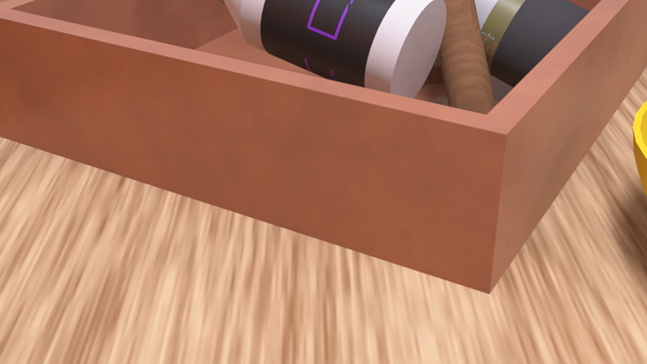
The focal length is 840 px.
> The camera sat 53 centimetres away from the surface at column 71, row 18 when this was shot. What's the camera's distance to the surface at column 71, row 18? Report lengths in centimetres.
53 centimetres.
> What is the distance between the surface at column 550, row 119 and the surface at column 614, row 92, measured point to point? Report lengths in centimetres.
About 15.1 centimetres.
